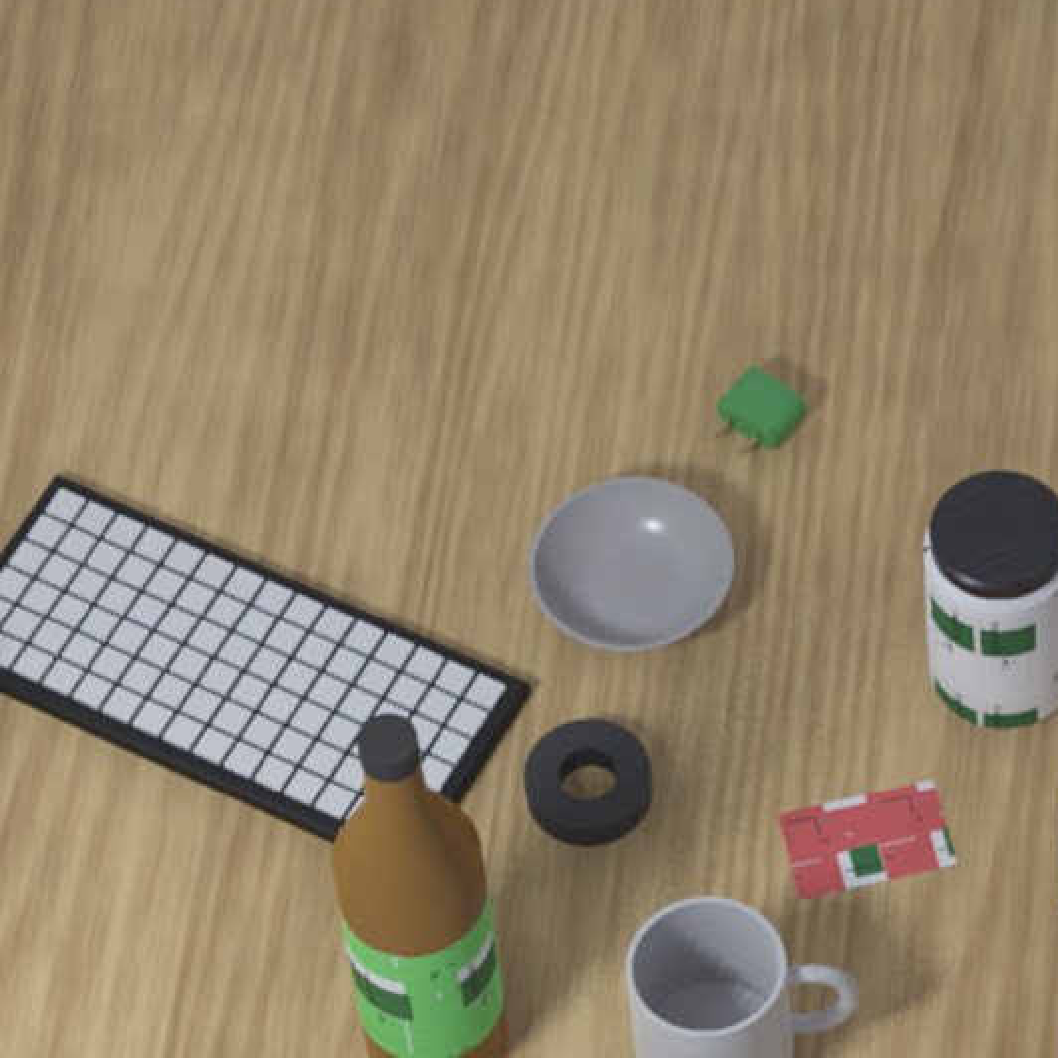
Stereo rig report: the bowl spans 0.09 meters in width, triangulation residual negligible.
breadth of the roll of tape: 0.06 meters
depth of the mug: 3.07 meters
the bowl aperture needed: 0.09 meters
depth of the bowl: 3.19 meters
